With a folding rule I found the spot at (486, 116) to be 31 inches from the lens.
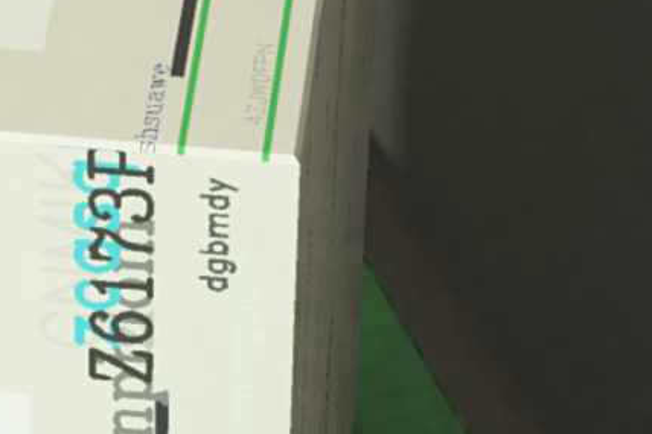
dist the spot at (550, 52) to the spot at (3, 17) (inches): 9
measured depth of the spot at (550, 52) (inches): 29
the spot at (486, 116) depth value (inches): 31
